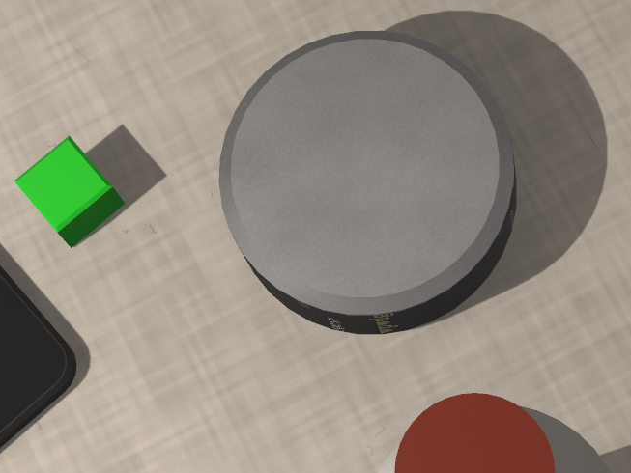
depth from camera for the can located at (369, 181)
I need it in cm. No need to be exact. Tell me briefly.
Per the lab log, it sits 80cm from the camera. The stated value is 80cm.
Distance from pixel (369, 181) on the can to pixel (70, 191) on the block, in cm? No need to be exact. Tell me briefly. 11cm
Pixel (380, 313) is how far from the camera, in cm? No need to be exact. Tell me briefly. It's 79cm away.
